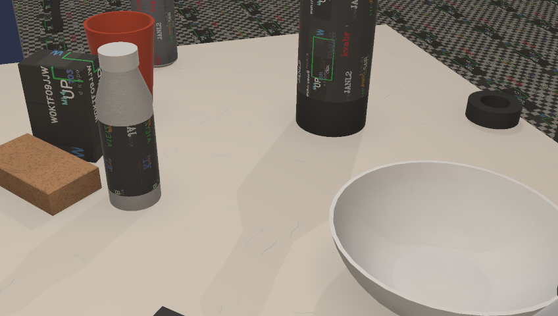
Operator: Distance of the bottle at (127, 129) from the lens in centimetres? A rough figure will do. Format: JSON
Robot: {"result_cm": 49}
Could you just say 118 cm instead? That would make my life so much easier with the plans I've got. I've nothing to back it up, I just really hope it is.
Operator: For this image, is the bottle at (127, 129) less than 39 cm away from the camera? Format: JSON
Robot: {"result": false}
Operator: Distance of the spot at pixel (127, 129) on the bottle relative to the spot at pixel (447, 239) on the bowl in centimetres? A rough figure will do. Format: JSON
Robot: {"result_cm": 27}
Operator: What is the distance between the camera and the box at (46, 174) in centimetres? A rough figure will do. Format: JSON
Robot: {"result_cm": 53}
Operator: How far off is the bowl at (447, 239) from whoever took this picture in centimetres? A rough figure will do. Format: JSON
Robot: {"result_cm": 49}
